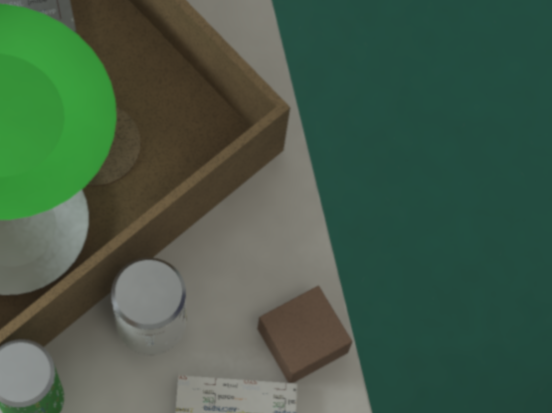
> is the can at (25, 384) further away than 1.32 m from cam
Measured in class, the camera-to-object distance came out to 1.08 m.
No
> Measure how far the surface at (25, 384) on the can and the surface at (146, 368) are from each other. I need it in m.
Approximately 0.13 m
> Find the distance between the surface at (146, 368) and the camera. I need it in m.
Approximately 1.18 m
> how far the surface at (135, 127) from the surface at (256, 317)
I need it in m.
Approximately 0.19 m
